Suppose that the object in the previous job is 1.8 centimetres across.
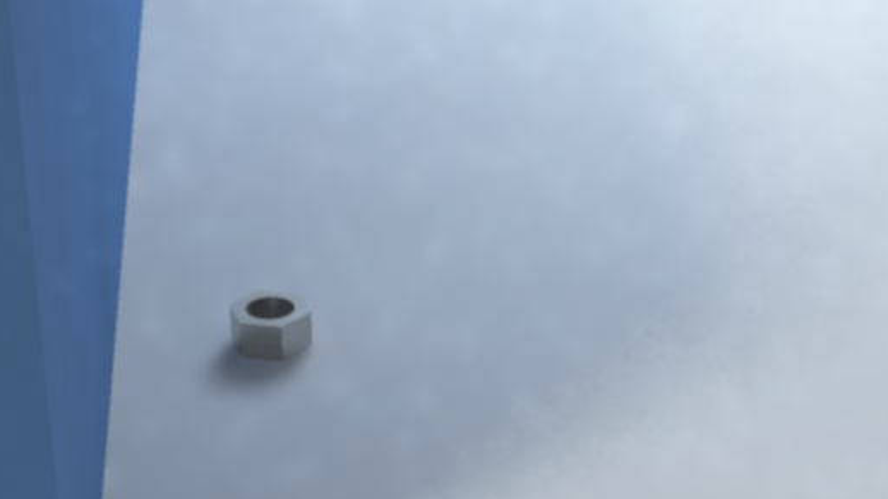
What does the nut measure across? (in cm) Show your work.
Distance from the camera ≈ 45.2 cm
Opposite edges: (232, 324), (311, 324)
Size in the image = 311 − 232 = 79 px
Focal length ≈ 2600 px
True size = distance from the camera × size in the image ÷ focal length = 45.2 × 79 ÷ 2600 = 1.4 cm
